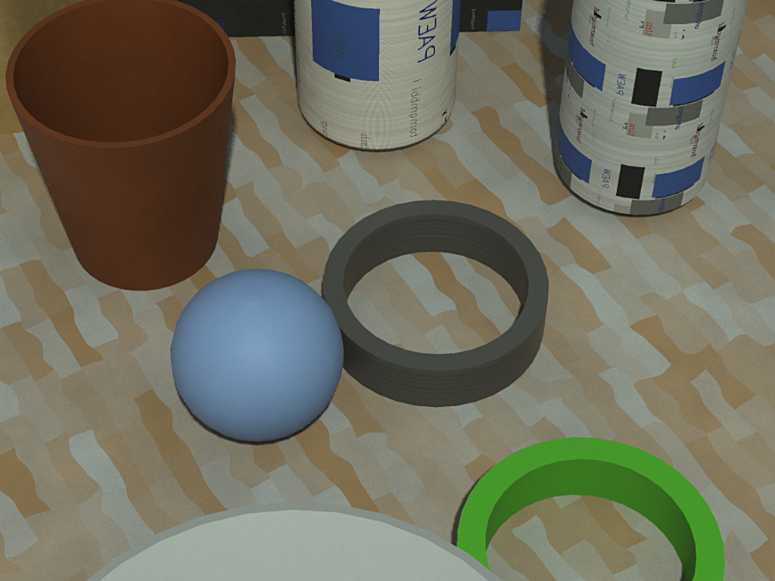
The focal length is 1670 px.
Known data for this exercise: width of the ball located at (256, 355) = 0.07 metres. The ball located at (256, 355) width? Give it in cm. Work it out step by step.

Physical size ≈ 7.0 cm, as given
Answer: 7.0 cm
